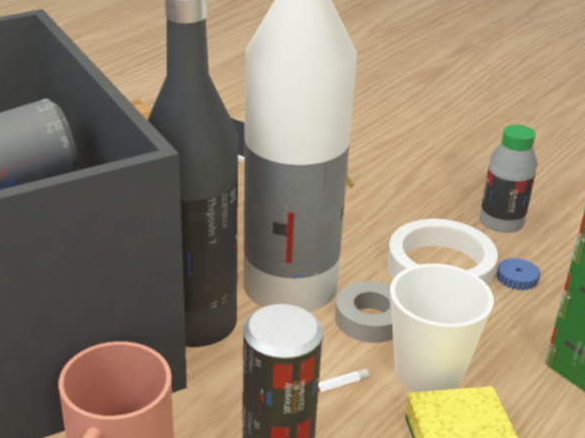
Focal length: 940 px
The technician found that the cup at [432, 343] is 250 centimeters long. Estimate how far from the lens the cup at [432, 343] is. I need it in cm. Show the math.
250 centimeters can't be right, so I'll go by the picture.
Real size ≈ 10.0 cm
Endpoints: (440, 265), (446, 389)
Apparent size = √((446 − 440)² + (389 − 265)²) = 124 px
Distance = focal length × real size ÷ apparent size = 940 × 10.0 ÷ 124 = 75.8 cm
